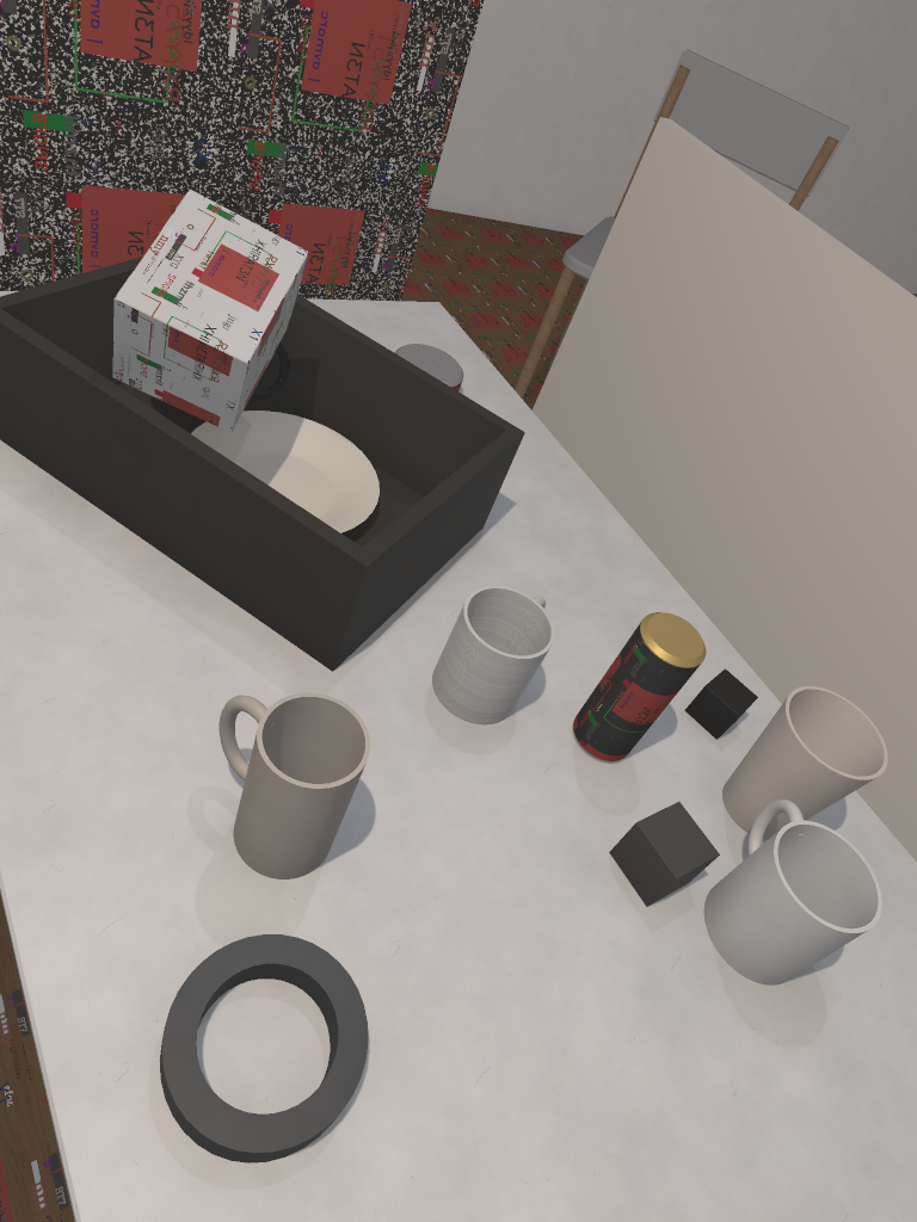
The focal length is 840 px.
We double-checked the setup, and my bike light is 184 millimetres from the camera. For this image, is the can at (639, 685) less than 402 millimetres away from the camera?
no
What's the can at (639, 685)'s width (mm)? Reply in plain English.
About 51 millimetres across.
